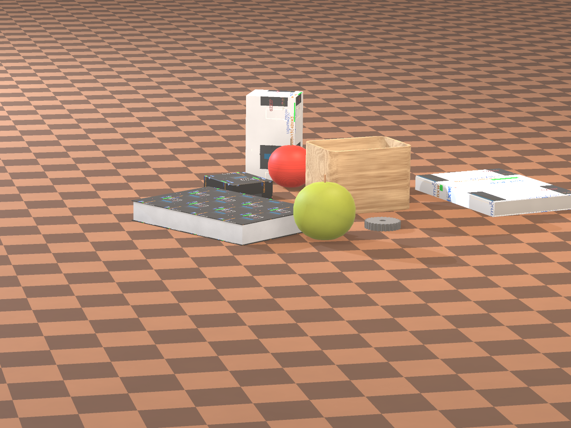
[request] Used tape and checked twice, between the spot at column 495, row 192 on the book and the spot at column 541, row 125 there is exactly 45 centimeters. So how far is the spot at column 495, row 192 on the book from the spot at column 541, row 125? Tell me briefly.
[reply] According to the information above, 45 centimeters.
